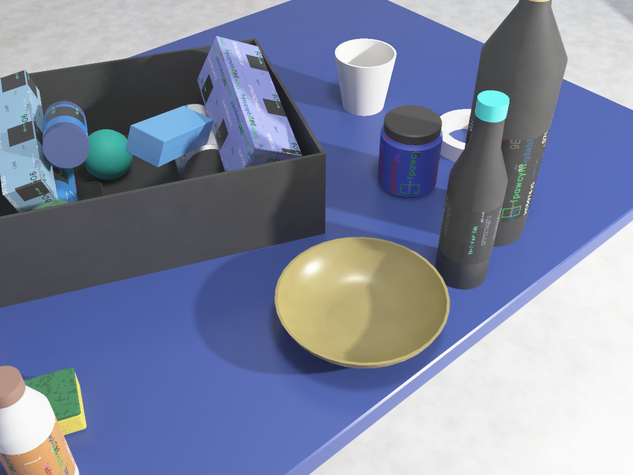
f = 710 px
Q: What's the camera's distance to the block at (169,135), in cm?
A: 79 centimetres
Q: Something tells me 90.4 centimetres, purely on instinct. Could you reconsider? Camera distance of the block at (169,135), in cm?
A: 79 centimetres
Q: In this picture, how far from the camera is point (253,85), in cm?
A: 88.3 centimetres
